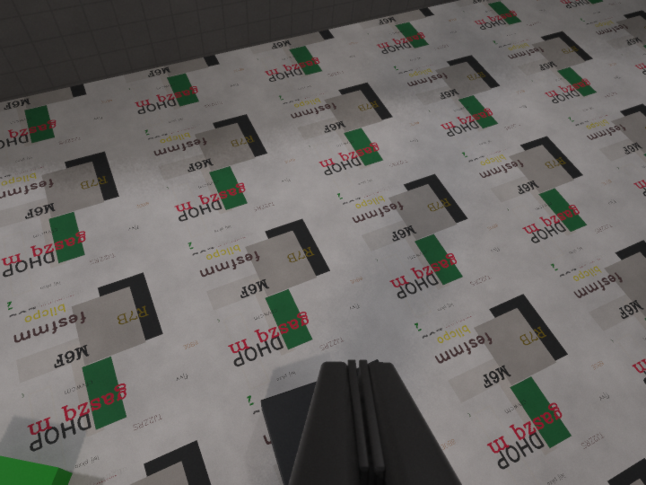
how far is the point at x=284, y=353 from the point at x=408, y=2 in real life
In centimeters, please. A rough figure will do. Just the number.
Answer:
57
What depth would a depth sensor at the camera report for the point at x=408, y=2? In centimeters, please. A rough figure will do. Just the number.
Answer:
74
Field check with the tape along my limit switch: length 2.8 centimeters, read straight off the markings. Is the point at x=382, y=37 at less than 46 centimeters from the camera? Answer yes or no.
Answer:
no
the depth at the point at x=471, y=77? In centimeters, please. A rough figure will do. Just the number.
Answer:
68
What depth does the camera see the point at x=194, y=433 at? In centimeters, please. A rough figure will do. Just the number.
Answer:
41
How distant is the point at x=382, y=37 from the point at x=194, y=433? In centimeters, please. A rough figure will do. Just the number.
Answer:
58
